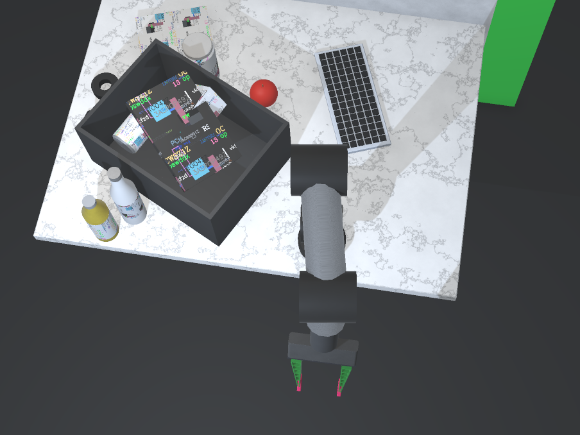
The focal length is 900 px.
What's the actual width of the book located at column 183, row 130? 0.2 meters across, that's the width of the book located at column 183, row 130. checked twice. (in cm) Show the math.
Actual size ~ 20.0 cm (as stated)
There's nothing to calculate: the width is 20.0 cm.
